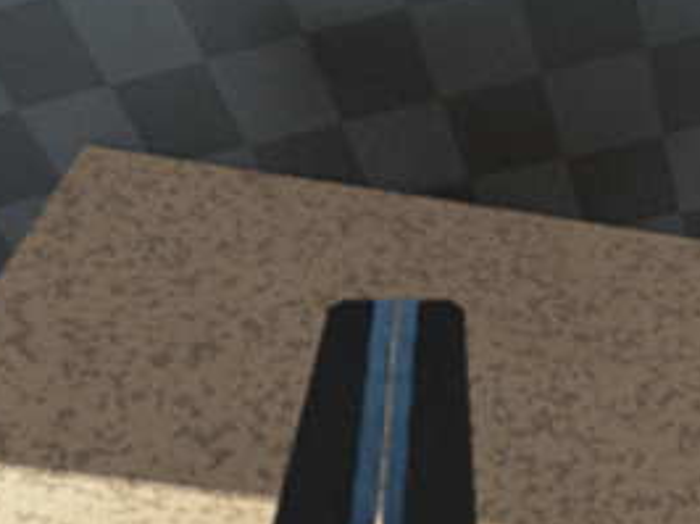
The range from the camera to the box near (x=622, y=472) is 186 millimetres.
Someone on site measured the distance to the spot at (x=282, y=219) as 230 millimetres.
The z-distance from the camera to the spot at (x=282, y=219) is 230 millimetres.
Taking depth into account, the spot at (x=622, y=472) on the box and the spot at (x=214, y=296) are 95 millimetres apart.
